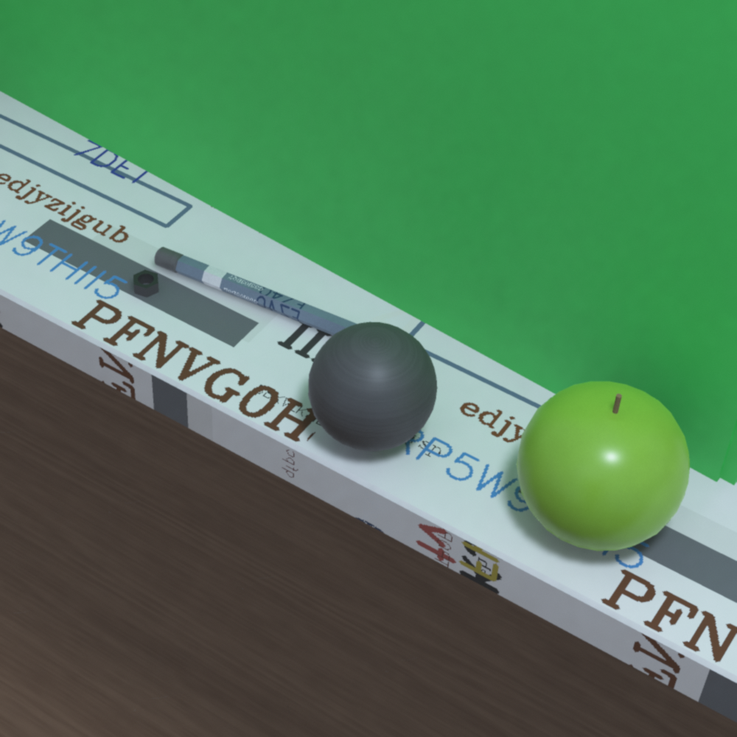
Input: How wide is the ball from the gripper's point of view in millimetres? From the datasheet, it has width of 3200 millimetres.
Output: About 60 millimetres, going by the photo. Is 3200 millimetres a typo?
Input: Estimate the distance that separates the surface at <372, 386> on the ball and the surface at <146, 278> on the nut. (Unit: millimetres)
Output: 176 millimetres.
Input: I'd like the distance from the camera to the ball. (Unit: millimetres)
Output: 720 millimetres.
